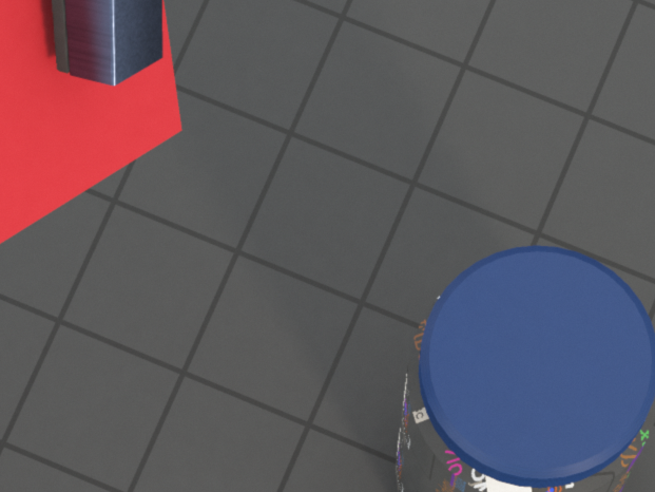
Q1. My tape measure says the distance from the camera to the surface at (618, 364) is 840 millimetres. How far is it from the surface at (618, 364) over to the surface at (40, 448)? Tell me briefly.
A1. The 3D distance between the surface at (618, 364) and the surface at (40, 448) comes to 236 millimetres.

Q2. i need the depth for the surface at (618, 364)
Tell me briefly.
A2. The surface at (618, 364) is at a depth of 840 millimetres.

